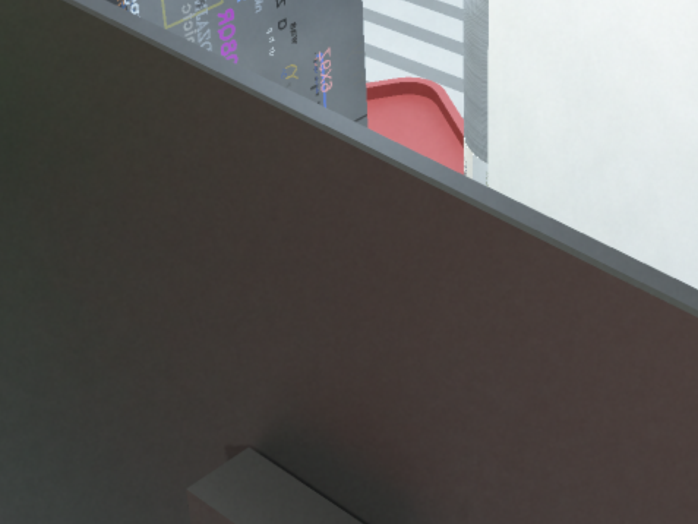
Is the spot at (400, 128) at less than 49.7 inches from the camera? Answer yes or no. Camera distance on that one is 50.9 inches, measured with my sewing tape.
no
